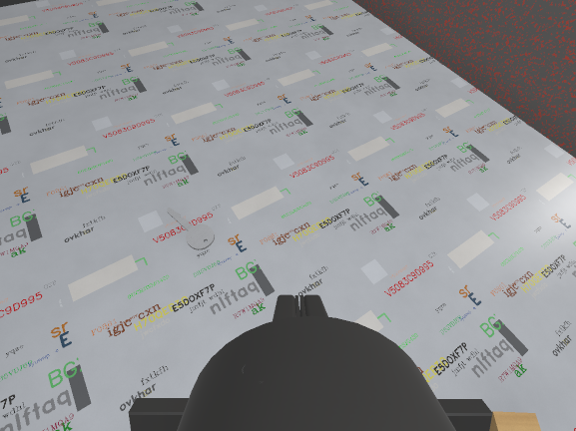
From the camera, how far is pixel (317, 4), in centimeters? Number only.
54.2
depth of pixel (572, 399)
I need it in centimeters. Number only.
24.5
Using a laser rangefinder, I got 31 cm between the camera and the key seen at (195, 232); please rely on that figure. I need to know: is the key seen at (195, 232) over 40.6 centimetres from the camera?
nope
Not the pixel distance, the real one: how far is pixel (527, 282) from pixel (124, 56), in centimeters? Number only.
58.9
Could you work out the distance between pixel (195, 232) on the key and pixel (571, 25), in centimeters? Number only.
51.9
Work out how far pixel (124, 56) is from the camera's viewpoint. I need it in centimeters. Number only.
45.5
